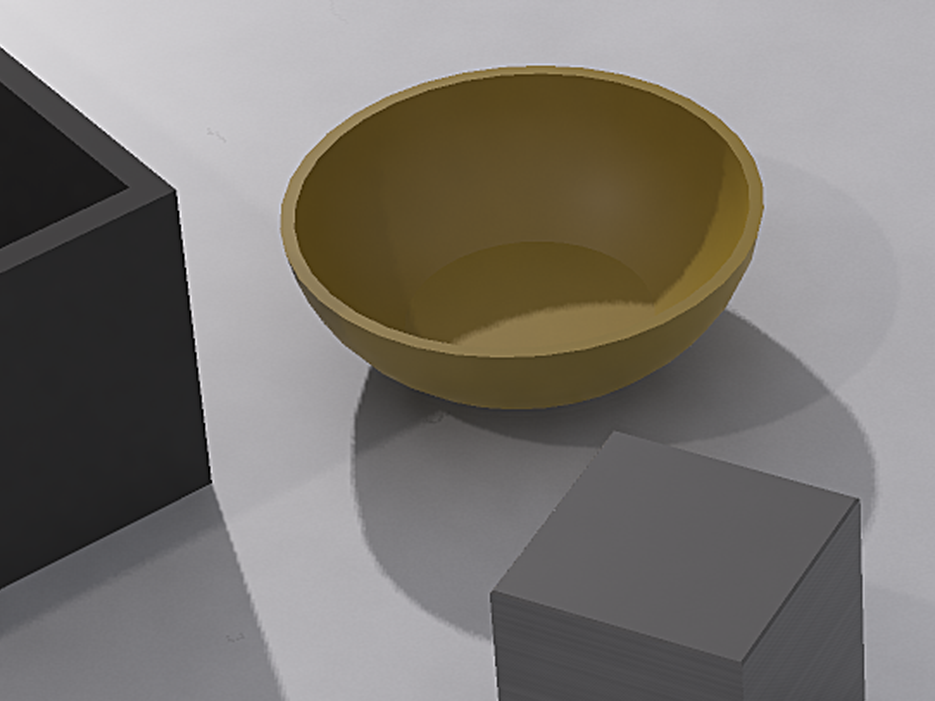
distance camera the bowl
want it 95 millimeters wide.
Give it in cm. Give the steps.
Physical size ≈ 9.8 cm
Edges: (282, 237), (756, 237)
Size in pixels = 756 - 282 = 474 px
Focal length ≈ 5610 px
Distance from the camera = focal length × physical size / size in pixels = 5610 × 9.8 / 474 = 116.0 cm
